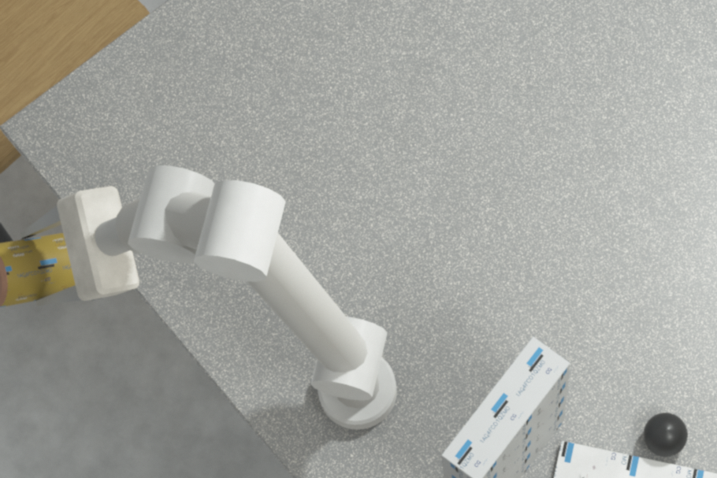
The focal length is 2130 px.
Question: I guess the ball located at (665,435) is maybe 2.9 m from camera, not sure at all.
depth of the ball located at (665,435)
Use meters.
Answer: 2.69 m, roughly.

